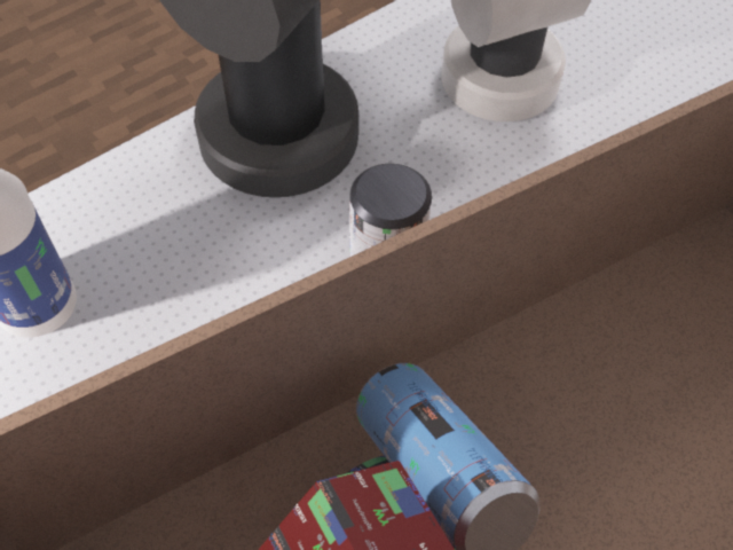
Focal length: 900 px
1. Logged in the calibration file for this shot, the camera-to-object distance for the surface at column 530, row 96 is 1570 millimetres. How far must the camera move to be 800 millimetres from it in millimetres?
770 millimetres
